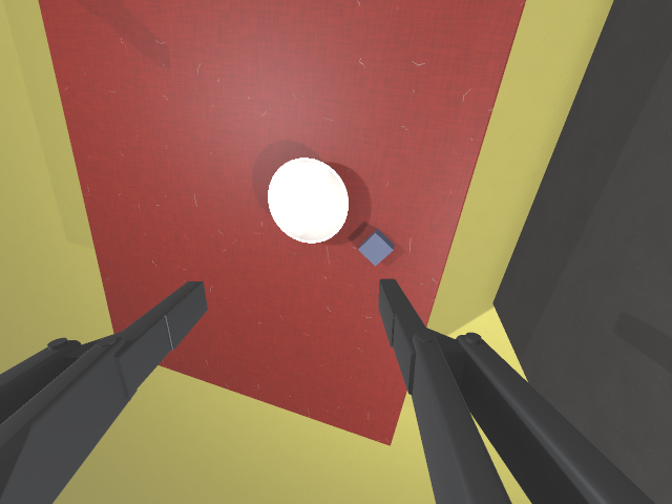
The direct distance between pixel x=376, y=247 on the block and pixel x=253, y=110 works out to 24 cm.
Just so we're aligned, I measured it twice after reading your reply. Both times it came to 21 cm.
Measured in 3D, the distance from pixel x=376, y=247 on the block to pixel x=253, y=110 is 21 cm.
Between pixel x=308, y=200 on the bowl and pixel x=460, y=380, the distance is 29 cm.
